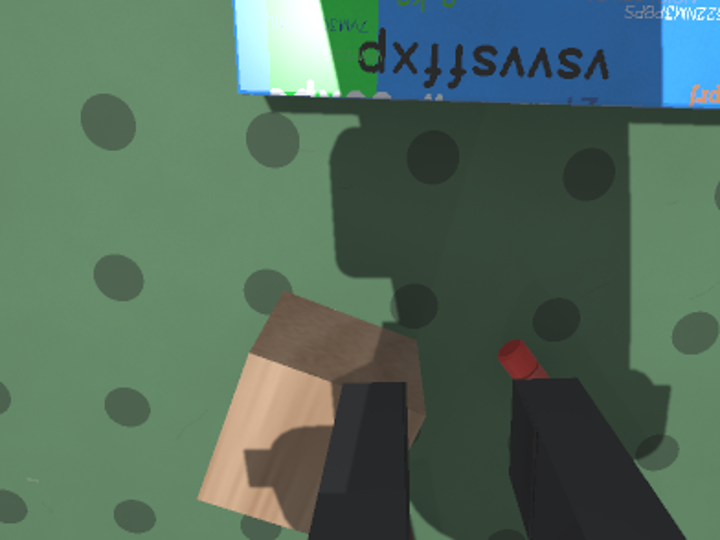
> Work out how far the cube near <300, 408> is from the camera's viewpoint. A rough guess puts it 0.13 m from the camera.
~0.14 m.
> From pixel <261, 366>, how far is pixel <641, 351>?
~0.13 m.
